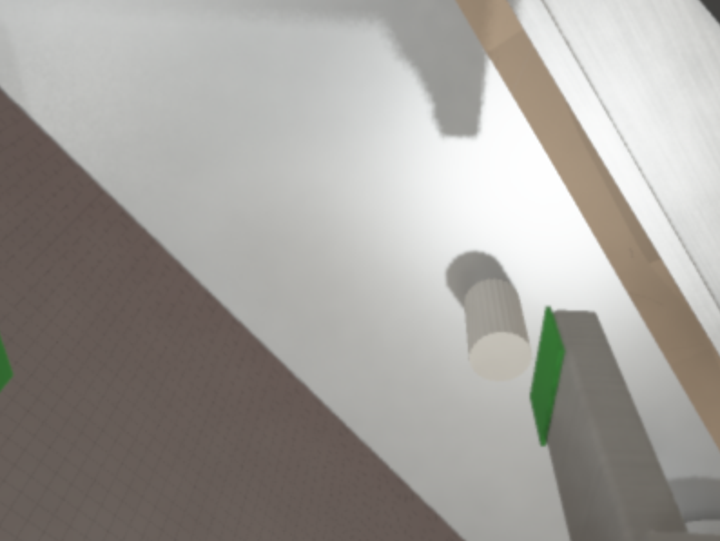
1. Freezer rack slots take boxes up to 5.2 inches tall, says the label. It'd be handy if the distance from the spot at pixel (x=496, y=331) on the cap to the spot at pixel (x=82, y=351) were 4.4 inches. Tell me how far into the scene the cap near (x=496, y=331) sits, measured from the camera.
7.4 inches
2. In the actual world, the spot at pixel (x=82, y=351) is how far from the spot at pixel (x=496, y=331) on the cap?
19.1 inches
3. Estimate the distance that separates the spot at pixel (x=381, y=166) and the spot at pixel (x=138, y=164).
2.8 inches
